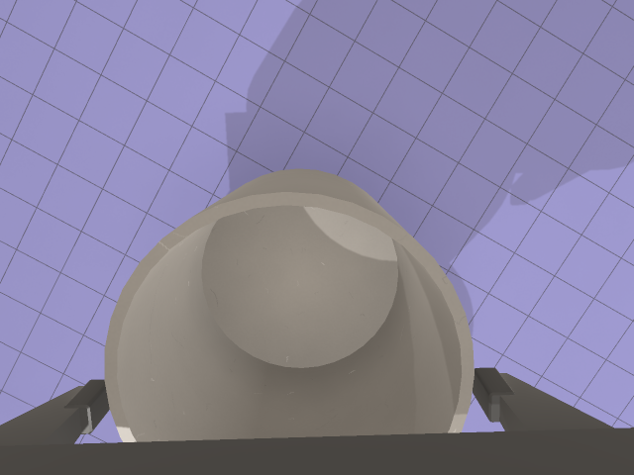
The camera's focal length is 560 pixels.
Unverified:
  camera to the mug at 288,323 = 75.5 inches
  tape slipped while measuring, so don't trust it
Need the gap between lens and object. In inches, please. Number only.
9.2
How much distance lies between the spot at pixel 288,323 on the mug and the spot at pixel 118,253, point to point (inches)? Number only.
3
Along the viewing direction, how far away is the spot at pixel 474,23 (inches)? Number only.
8.6
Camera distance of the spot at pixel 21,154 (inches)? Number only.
8.9
